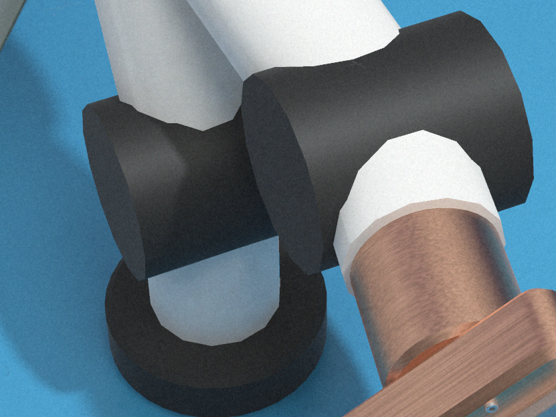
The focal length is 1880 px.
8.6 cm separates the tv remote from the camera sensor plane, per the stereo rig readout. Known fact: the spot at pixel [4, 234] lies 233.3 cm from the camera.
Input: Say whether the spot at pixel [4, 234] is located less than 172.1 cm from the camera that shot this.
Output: no
